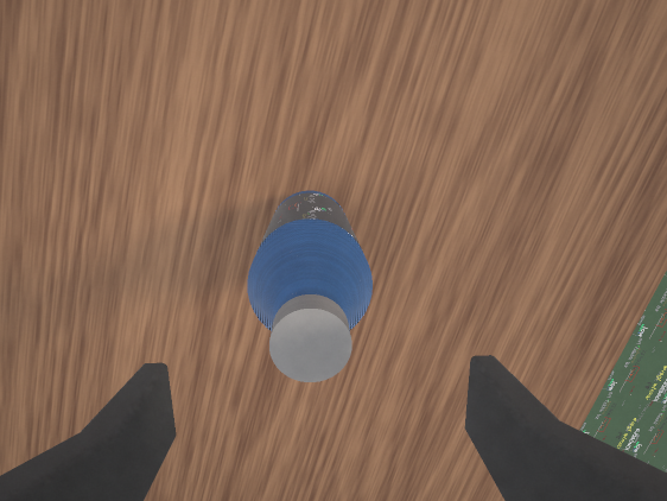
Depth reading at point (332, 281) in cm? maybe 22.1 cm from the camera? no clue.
Its depth is about 16.7 cm.
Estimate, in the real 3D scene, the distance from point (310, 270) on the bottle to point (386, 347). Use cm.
About 21.7 cm, straight-line.
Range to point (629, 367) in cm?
I'd say 111.3 cm.
